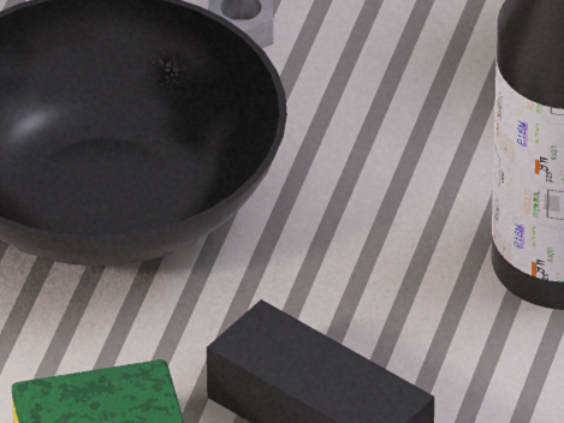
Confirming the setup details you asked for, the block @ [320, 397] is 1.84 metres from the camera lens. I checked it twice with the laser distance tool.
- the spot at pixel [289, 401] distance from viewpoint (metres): 1.84
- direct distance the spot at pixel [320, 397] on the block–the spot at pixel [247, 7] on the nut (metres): 0.21
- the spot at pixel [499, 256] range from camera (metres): 1.9
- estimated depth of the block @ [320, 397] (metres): 1.84
